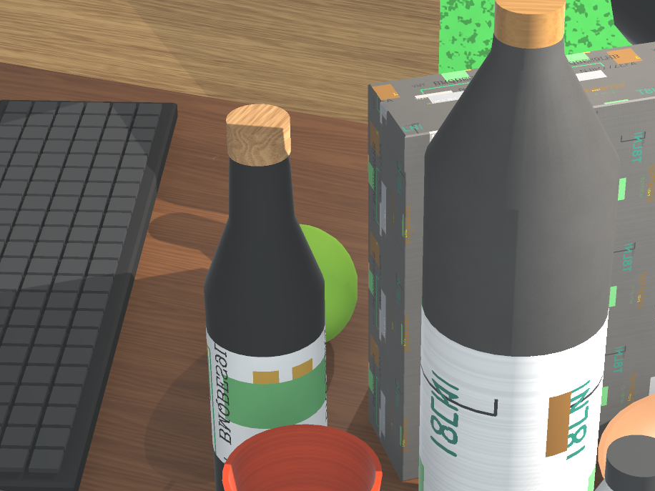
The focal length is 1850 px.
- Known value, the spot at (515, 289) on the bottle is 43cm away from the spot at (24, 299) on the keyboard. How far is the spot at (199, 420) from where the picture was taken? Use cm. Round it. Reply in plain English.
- In camera coordinates, the spot at (199, 420) has a depth of 110cm.
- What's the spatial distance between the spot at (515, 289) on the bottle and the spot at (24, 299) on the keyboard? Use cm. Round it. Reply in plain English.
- Between the spot at (515, 289) on the bottle and the spot at (24, 299) on the keyboard, the distance is 43cm.
